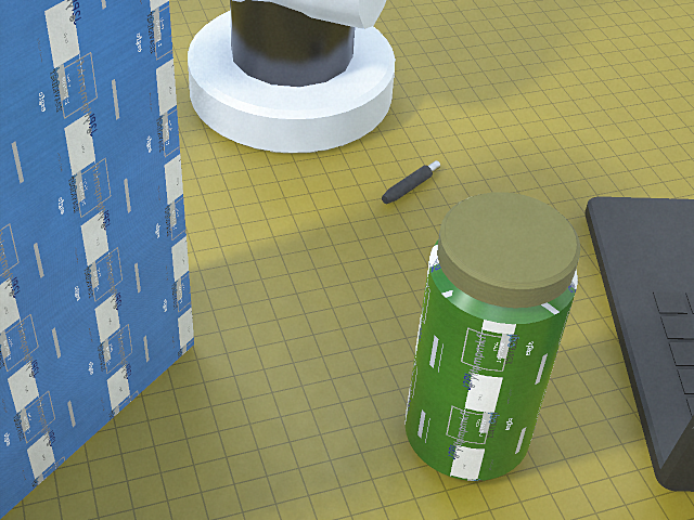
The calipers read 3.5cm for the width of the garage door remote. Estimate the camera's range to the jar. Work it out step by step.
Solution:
True size ≈ 6.2 cm
Edges: (421, 316), (556, 356)
Size in the image = √((556 − 421)² + (356 − 316)²) = 141 px
Focal length ≈ 1050 px
Depth = focal length × true size ÷ size in the image = 1050 × 6.2 ÷ 141 = 46.2 cm
